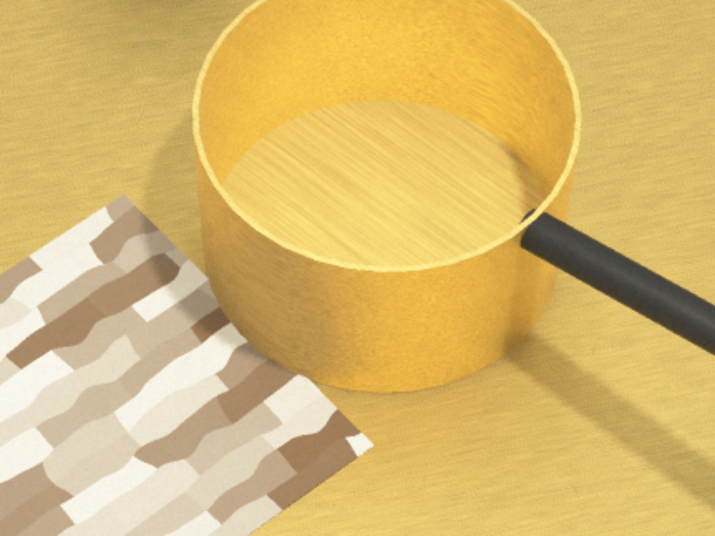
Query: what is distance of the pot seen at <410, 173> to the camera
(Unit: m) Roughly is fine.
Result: 1.9 m
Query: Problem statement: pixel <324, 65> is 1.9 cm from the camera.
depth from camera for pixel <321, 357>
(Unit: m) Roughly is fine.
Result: 1.8 m
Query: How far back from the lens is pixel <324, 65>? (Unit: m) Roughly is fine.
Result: I think there's been a mix-up: it looks like 1.9 m, not 1.9 cm.
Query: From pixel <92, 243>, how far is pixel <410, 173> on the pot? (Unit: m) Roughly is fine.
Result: 0.2 m
